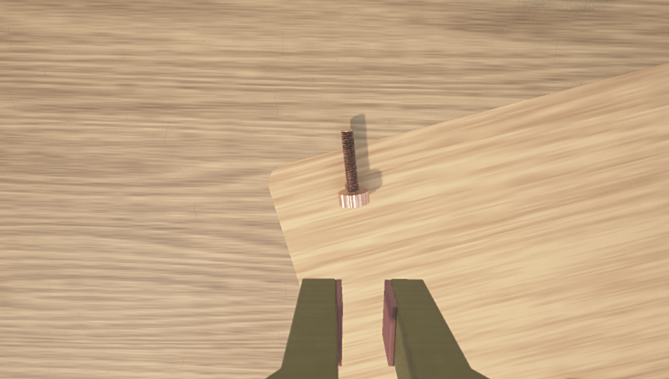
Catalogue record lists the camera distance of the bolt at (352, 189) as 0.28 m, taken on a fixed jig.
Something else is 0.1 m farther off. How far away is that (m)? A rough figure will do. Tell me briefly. Going by the figure you gave, it's 0.38 m.
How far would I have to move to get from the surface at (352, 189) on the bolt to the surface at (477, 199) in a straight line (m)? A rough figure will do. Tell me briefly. It comes to 0.08 m.
